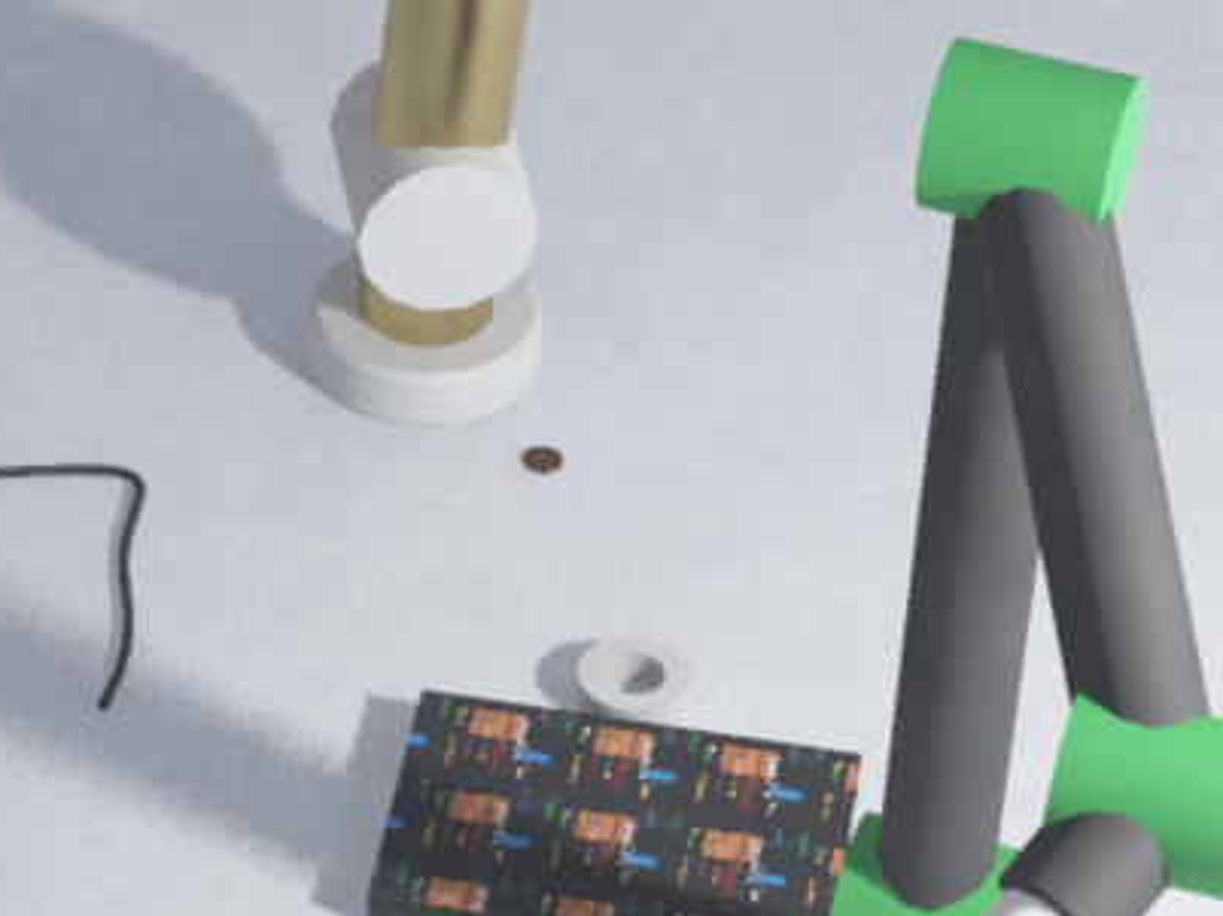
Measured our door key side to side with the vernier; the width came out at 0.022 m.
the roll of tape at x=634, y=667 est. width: 0.06 m
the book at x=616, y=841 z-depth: 3.16 m
